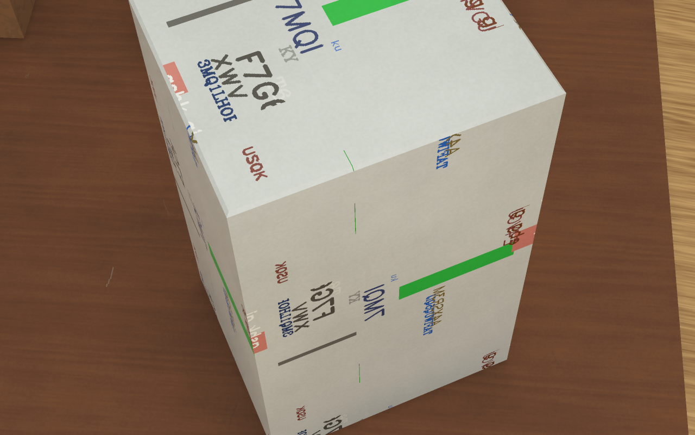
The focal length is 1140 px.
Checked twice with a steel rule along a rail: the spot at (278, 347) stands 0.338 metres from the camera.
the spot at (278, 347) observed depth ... 0.338 metres
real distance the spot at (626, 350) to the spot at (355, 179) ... 0.185 metres
